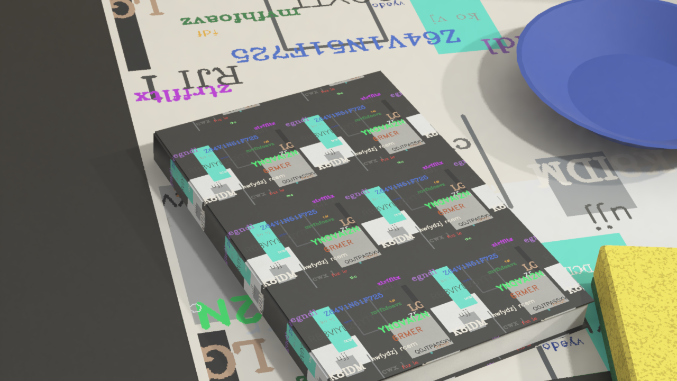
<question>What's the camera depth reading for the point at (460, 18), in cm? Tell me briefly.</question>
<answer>The depth is 90.3 centimetres.</answer>
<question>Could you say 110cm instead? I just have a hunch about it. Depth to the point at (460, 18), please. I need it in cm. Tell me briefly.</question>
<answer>I'd estimate 90.3 centimetres.</answer>
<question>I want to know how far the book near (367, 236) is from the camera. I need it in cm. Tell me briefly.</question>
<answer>It's about 71.7 centimetres away.</answer>
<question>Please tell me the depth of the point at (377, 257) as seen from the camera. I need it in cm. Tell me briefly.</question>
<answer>Somewhere near 70.6 centimetres.</answer>
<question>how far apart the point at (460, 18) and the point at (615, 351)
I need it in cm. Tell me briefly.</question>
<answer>About 29.5 centimetres apart.</answer>
